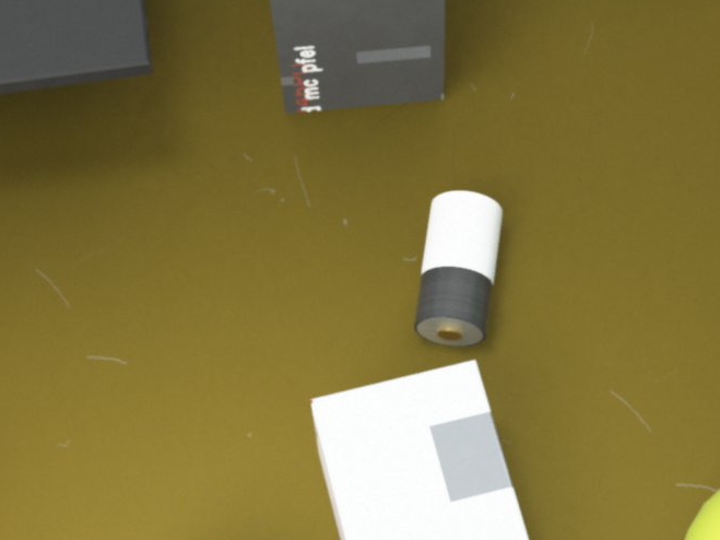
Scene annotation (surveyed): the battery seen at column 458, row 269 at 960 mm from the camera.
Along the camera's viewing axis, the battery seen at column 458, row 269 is 960 mm out.
